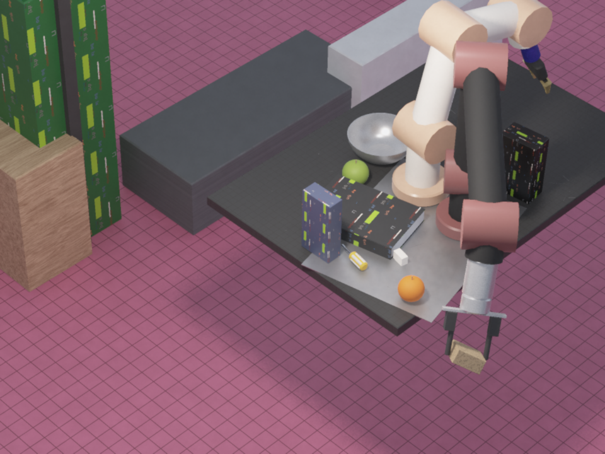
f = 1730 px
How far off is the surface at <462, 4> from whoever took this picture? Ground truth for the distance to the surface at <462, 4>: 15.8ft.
15.8ft.
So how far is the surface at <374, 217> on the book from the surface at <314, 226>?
0.5ft.
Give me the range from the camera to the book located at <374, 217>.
11.4ft.
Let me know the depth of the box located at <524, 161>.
11.5ft.
